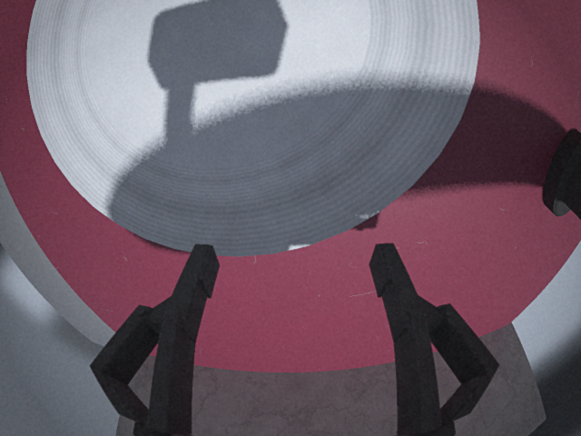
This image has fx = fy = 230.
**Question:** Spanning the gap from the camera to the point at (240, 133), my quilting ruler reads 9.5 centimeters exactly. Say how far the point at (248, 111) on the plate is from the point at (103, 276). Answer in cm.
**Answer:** Straight line: 21.6 centimeters.

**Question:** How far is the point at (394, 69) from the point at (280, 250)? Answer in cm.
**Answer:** It comes to 10.5 centimeters.

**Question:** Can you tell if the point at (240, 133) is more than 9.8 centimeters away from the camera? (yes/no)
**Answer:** no

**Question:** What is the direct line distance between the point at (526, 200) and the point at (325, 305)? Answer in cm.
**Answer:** 20.5 centimeters

